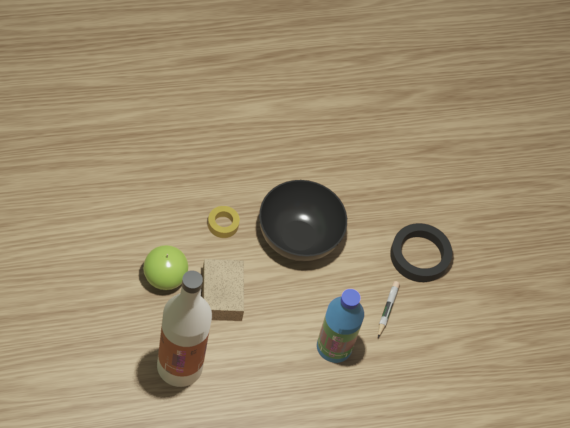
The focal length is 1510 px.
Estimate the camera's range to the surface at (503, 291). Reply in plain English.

Depth: 8.7 feet.

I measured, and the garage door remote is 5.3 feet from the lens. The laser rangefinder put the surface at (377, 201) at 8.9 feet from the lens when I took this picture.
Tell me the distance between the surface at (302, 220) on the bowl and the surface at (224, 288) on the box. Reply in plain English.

I get 0.7 feet.

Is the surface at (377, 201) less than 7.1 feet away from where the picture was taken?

nope

